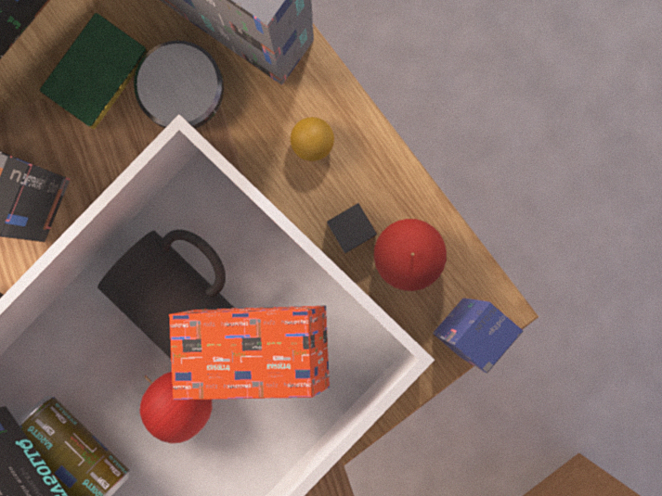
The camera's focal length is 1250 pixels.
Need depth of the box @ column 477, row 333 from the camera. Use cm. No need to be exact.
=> 102 centimeters.
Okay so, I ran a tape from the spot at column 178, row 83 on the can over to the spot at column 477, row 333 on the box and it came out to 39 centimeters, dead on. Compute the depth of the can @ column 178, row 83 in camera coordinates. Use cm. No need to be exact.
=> 120 centimeters.
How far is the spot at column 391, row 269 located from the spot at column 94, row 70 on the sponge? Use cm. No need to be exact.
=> 34 centimeters.
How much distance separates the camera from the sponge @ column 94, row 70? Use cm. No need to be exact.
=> 120 centimeters.
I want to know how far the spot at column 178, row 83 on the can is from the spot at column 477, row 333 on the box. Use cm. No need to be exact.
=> 39 centimeters.
